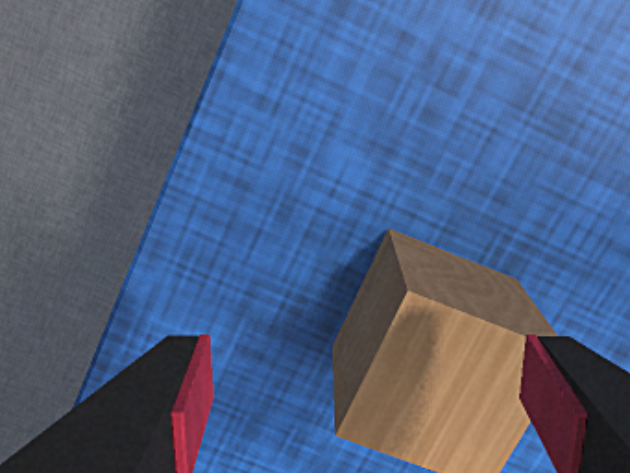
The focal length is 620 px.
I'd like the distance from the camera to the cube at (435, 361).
18.9 cm
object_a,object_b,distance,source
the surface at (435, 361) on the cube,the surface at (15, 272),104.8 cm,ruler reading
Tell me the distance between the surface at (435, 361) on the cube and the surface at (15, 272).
104.8 cm
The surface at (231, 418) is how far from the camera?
24.5 cm
